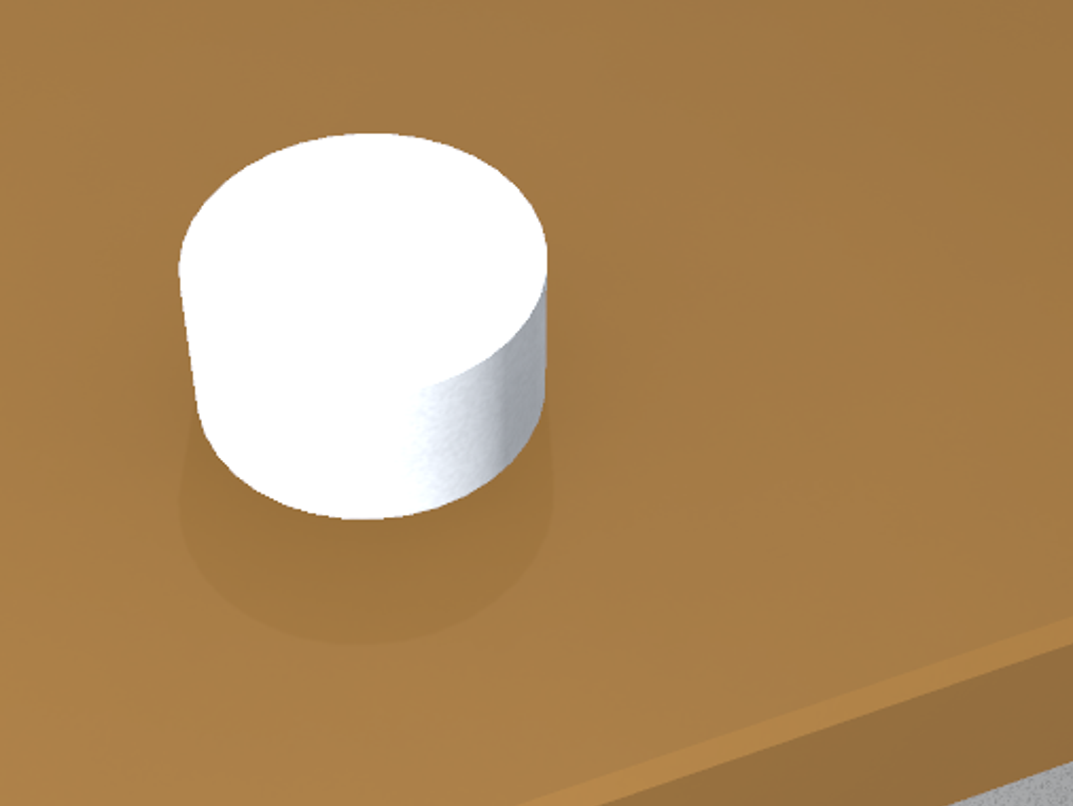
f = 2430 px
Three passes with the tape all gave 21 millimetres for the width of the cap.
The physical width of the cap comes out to 21 millimetres.
